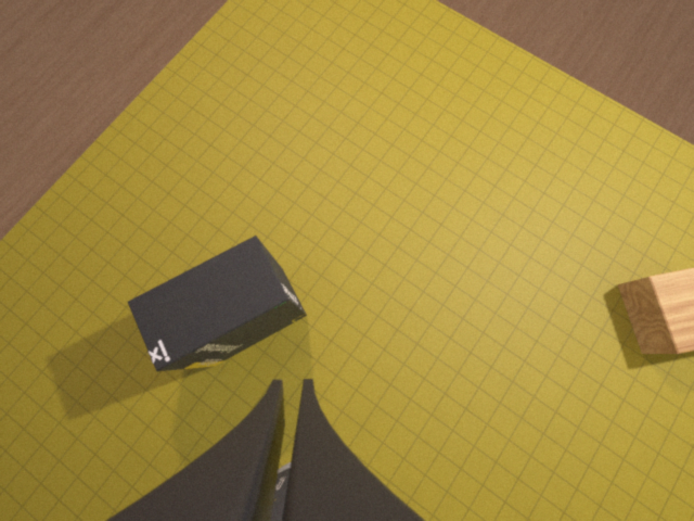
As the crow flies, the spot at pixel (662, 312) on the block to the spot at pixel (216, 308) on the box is 26.4cm.
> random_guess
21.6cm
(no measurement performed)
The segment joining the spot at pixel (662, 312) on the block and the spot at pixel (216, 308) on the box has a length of 26.4cm.
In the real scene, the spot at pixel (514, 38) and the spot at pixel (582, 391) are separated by 153.2cm, point to point.
